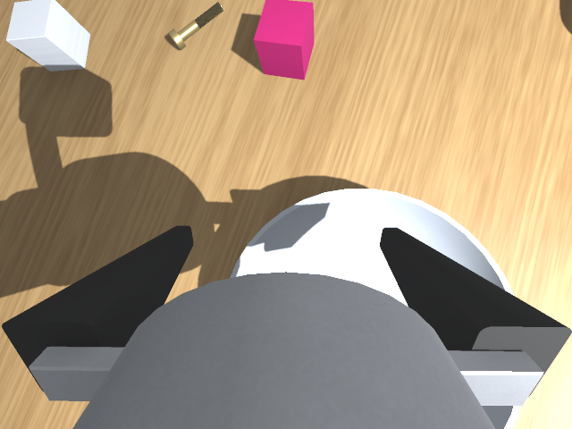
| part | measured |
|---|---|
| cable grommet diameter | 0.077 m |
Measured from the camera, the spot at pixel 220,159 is 0.215 m away.
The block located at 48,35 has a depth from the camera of 0.214 m.
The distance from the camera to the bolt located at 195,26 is 0.228 m.
